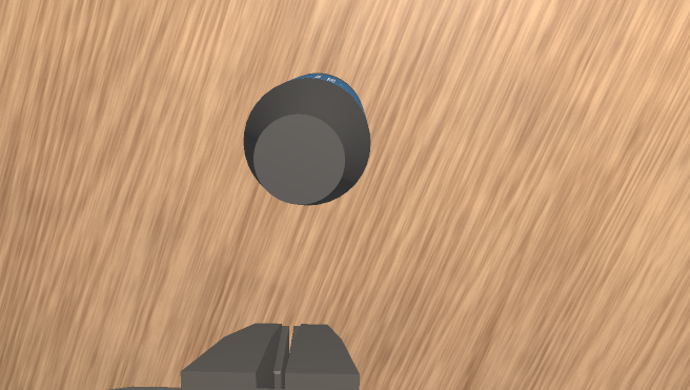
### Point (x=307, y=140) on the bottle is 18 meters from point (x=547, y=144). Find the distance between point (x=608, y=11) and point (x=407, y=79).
Roughly 0.107 meters.

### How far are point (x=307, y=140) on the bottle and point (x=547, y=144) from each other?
About 0.176 meters, going by the photo. Is 18 meters a typo?

